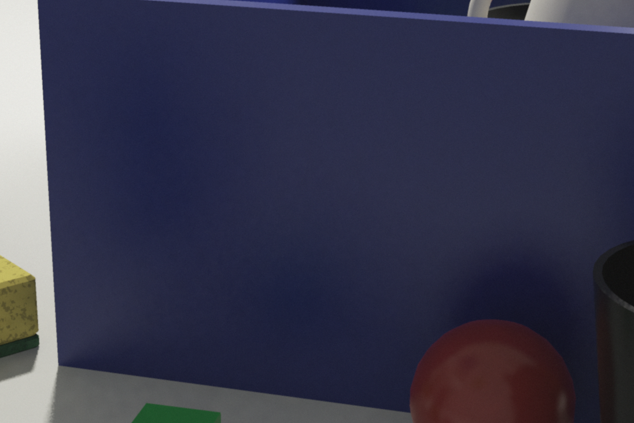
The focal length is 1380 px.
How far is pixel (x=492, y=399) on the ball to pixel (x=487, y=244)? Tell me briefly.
Around 0.078 meters.
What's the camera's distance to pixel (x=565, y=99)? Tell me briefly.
Roughly 0.526 meters from the viewpoint.
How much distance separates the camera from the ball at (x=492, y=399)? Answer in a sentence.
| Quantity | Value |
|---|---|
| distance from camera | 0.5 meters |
I'll go with the given 0.5 meters.
